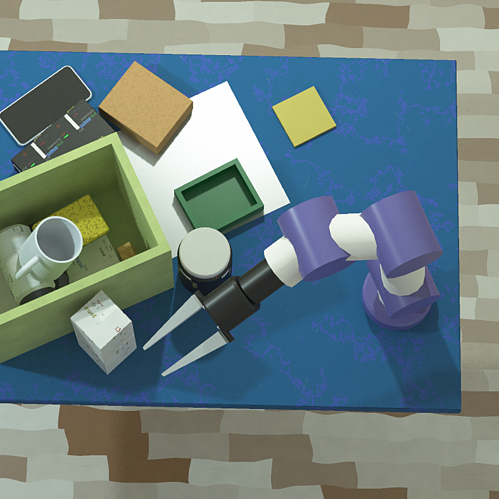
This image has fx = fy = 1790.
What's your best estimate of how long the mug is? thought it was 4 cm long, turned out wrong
10 cm.
